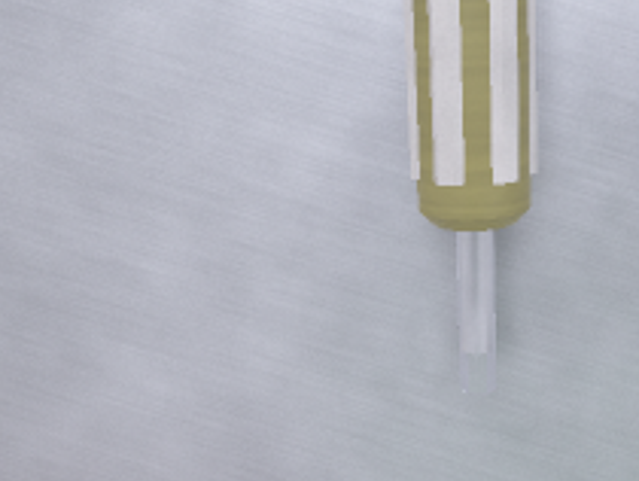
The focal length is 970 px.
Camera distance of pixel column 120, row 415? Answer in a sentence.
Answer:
The range from the camera to pixel column 120, row 415 is 24.2 cm.
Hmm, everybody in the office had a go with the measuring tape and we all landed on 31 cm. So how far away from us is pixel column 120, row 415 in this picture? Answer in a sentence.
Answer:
In camera coordinates, pixel column 120, row 415 has a depth of 31 cm.
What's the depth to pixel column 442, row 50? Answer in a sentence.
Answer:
Relative to the camera, pixel column 442, row 50 sits at a depth of 23.3 cm.
